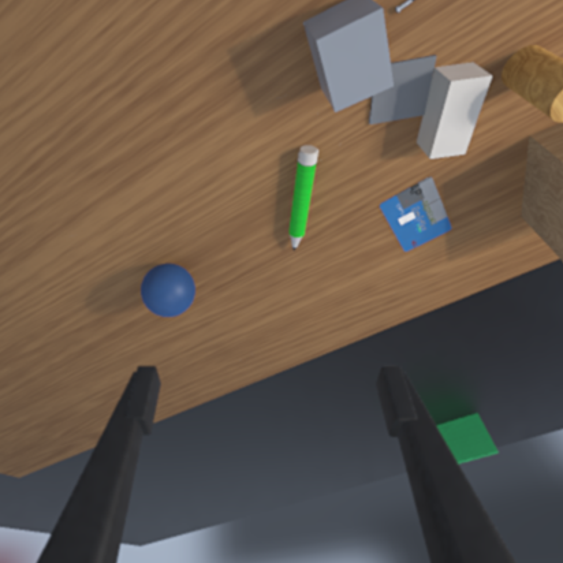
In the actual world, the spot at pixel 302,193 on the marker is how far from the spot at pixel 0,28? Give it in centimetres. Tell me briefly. About 25.2 cm.
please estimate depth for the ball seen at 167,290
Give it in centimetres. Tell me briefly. Roughly 38.3 cm.
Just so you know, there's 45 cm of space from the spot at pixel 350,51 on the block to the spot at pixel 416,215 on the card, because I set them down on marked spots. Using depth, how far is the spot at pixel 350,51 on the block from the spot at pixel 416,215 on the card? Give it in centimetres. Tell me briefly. 45 cm
